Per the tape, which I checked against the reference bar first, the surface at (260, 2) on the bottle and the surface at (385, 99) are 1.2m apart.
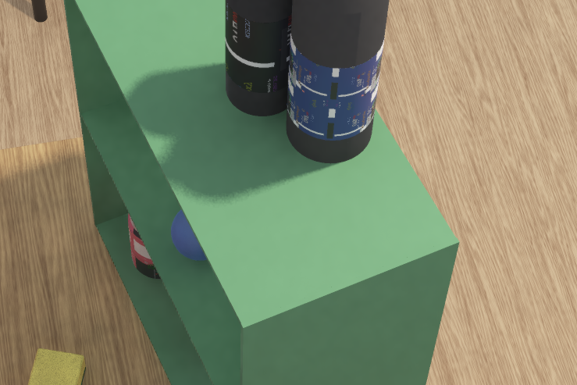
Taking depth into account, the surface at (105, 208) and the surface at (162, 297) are 0.11m apart.
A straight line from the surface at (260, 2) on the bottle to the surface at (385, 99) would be 1.2m long.
